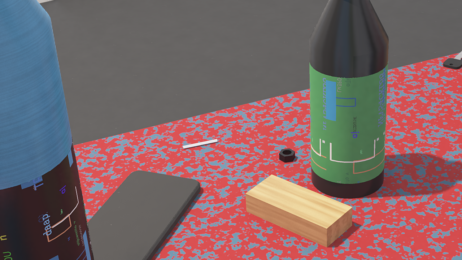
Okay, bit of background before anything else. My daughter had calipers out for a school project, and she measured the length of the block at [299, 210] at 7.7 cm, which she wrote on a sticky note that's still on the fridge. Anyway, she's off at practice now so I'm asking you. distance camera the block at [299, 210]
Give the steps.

Actual span ≈ 7.7 cm (given)
Edge pixels: (249, 190), (346, 230)
Span in the image = √((346 - 249)² + (230 - 190)²) = 105 px
Focal length ≈ 840 px
Distance from the camera = focal length × actual span / span in the image = 840 × 7.7 / 105 = 61.6 cm
